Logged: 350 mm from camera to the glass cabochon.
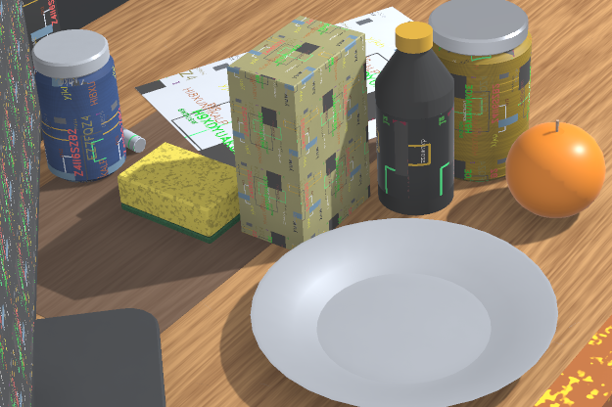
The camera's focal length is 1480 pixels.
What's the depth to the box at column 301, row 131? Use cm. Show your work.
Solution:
Actual size ≈ 17.9 cm
Edge pixels: (295, 19), (302, 242)
Size in pixels = sqrt((302 - 295)^2 + (242 - 19)^2) = 223 px
Distance from the camera = focal length * actual size / size in pixels = 1480 * 17.9 / 223 = 118.8 cm
